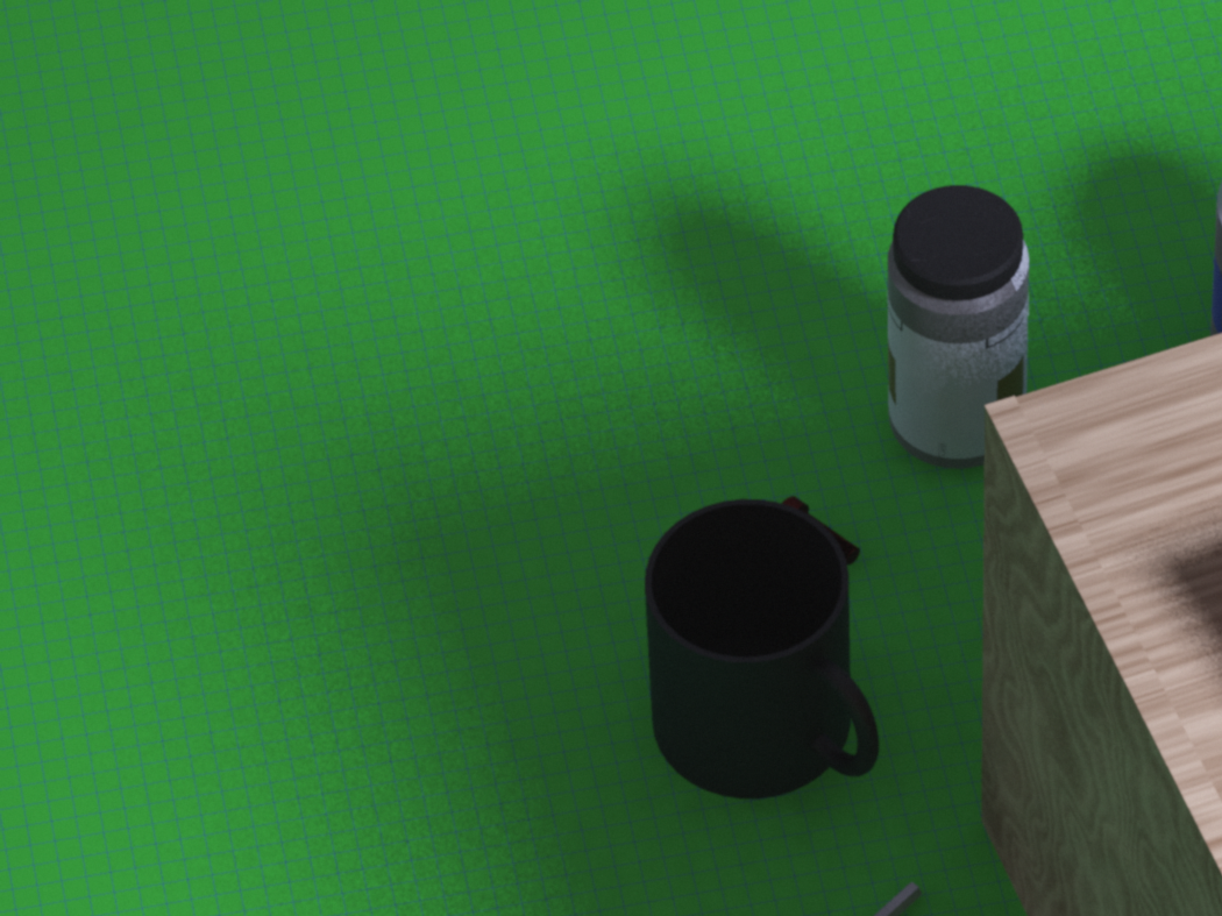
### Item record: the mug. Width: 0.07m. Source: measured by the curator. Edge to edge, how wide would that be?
In reality, the mug is 0.07m wide.

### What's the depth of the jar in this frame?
The jar has a depth from the camera of 2.49m.

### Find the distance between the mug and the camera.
The mug sits 2.51m from the camera.

